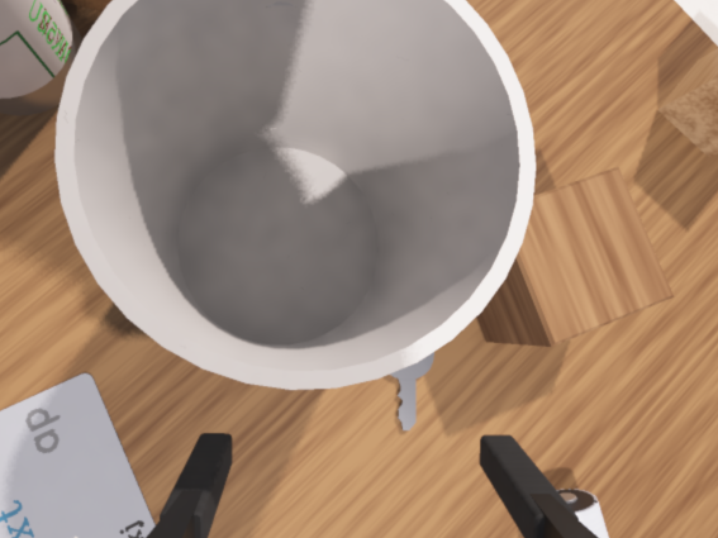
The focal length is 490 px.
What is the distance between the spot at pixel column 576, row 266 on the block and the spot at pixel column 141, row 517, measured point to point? ~17.5 cm
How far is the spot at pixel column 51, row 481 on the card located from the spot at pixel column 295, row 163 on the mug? The distance is about 14.9 cm.
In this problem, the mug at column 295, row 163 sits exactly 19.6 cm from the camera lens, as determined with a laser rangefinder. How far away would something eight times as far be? That would be 156.8 cm.
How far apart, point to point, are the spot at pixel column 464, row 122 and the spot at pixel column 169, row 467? Straight line: 15.6 cm.
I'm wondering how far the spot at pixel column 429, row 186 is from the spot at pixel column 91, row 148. I get 8.7 cm.
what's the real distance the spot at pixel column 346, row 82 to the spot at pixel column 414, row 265 5.6 cm
